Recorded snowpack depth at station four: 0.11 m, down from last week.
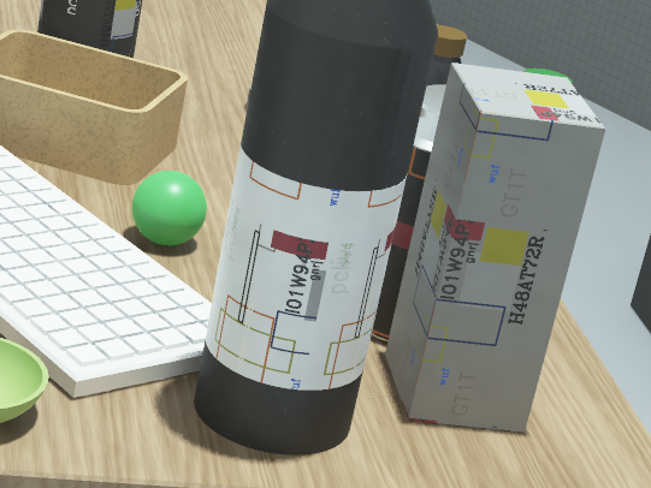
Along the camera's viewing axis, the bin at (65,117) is 1.259 m out.
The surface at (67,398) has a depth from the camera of 0.987 m.
